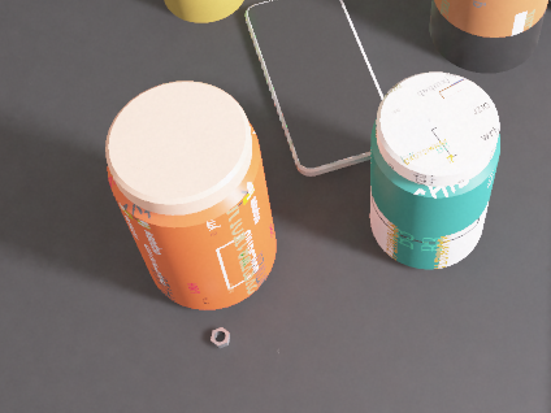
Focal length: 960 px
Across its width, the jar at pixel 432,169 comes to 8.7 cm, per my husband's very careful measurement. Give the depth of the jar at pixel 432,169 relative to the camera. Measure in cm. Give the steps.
Real size = 8.7 cm, as given
Edge pixels: (371, 170), (495, 170)
Size in the image = 495 − 371 = 124 px
Depth = focal length × real size ÷ size in the image = 960 × 8.7 ÷ 124 = 67.4 cm
